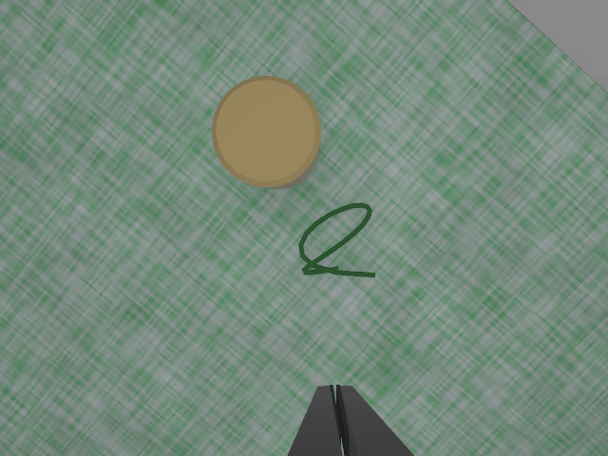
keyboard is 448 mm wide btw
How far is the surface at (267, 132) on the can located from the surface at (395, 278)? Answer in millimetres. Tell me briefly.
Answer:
About 198 mm, straight-line.
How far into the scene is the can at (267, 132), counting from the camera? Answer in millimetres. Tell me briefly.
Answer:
About 256 mm from the camera.
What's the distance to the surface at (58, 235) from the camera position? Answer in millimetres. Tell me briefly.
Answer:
Roughly 378 mm.
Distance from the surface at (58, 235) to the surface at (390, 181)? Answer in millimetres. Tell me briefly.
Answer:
Around 327 mm, point to point.
